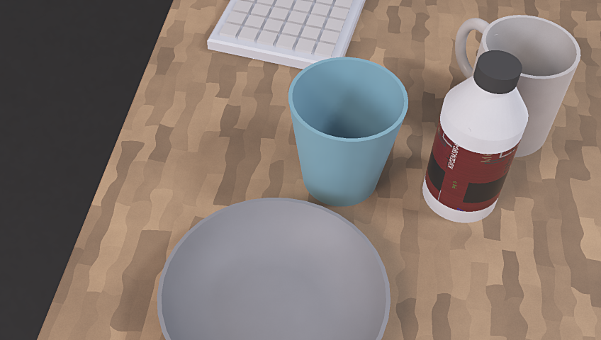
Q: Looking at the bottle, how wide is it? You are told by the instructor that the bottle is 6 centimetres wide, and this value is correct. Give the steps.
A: Real span = 6.0 cm (given)
Answer: 6.0 cm
